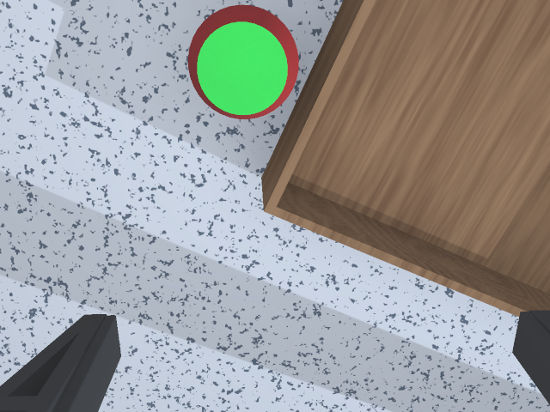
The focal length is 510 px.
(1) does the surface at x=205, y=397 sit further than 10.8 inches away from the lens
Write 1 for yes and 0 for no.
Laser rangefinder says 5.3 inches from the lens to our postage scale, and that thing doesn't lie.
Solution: 1
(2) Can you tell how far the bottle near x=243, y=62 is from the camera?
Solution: 6.7 inches
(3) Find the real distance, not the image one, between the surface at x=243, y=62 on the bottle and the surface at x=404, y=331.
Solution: 8.4 inches
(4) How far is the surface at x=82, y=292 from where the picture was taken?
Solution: 11.8 inches
